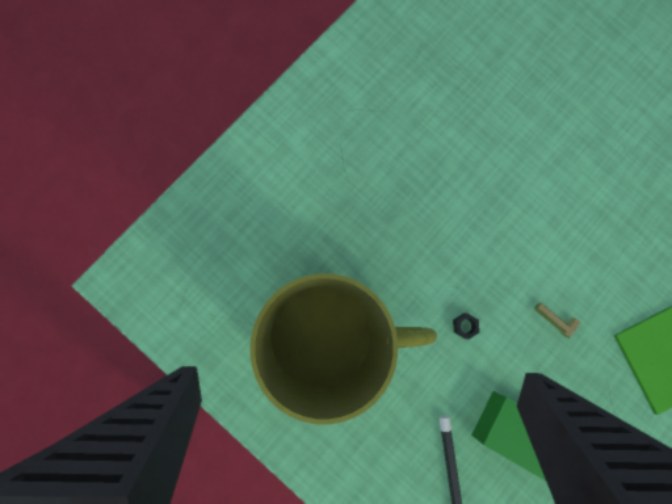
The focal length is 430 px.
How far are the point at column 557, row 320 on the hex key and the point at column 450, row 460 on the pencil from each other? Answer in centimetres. About 14.8 cm.
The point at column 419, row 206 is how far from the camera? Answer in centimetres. About 38.9 cm.
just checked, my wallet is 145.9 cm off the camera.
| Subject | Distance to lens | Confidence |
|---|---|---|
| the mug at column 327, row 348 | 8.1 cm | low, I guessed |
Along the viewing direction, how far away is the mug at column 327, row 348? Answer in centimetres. About 36.4 cm.
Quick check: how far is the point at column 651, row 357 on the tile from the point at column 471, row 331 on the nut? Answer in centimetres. About 16.1 cm.
